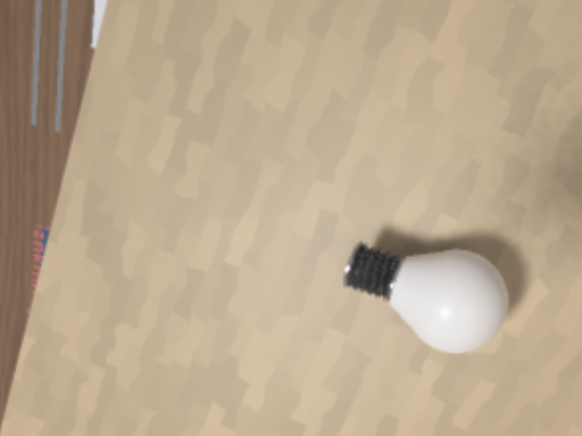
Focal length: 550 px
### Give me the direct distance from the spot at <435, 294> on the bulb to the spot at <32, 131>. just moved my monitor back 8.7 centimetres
26 centimetres

